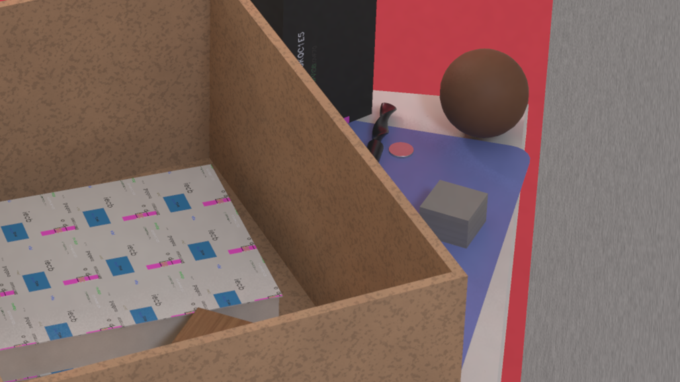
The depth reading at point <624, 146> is 3.39 m.
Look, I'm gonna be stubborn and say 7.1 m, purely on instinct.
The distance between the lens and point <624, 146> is 3.39 m.
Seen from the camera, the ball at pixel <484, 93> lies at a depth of 2.17 m.
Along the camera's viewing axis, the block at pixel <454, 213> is 2.1 m out.
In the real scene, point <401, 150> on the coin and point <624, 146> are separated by 1.22 m, point to point.
